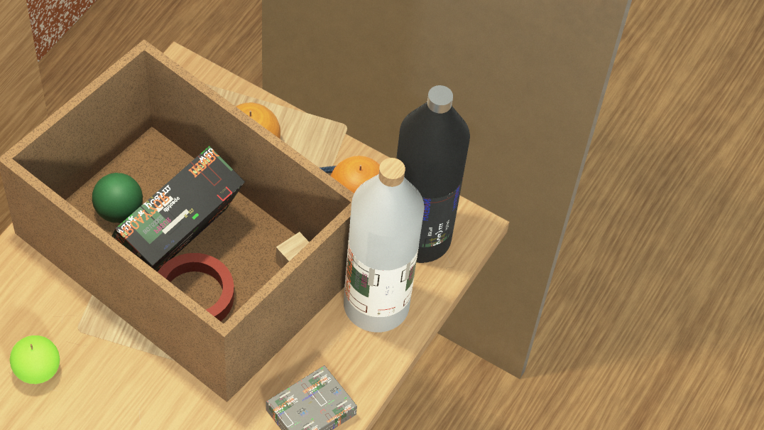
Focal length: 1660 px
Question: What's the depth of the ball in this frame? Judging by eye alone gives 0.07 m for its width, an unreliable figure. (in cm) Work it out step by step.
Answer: Physical size ≈ 6.4 cm
Endpoints: (97, 212), (134, 180)
Size in pixels = √((134 − 97)² + (212 − 180)²) = 49 px
Depth = focal length × physical size ÷ size in pixels = 1660 × 6.4 ÷ 49 = 216.8 cm
